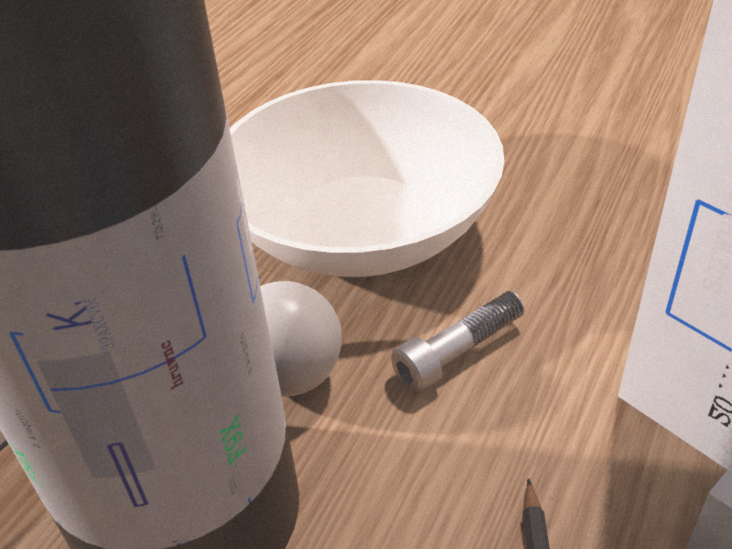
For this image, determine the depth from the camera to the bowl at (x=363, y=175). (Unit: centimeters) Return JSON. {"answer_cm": 41}
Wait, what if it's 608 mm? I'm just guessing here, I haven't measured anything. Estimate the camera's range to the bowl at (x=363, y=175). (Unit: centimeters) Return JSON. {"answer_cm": 41}
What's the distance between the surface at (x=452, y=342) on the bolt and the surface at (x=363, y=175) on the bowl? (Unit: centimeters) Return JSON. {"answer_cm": 12.7}
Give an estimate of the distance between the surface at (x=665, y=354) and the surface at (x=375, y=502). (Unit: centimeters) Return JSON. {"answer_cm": 10.9}
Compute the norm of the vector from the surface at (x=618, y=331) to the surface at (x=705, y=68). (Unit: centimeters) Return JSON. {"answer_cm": 14.1}
